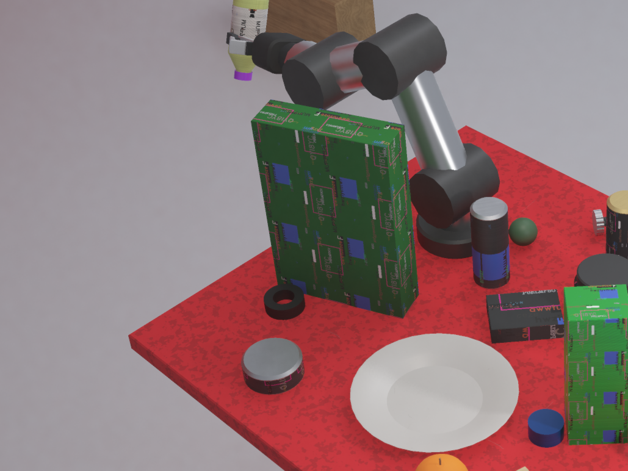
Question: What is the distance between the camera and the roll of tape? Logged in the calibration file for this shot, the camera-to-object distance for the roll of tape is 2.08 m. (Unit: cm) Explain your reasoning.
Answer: Distance from the camera ≈ 208.0 cm (given)
There's nothing to calculate: the depth is 208.0 cm.
